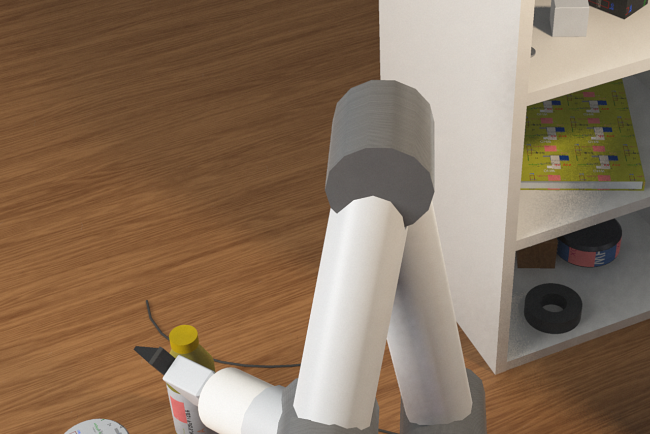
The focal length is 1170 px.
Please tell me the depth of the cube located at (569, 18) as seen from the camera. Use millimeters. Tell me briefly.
That's 1186 mm.
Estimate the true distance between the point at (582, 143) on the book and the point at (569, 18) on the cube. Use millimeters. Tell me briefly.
I'd say 208 mm.
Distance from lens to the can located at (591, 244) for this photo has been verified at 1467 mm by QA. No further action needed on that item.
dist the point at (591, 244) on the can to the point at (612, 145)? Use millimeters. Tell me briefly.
It comes to 169 mm.
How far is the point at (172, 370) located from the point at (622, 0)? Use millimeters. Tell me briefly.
I get 595 mm.
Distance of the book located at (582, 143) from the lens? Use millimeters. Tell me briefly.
The camera is 1352 mm from the book located at (582, 143).
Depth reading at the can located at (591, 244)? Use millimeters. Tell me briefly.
1467 mm, going by the figure you gave.
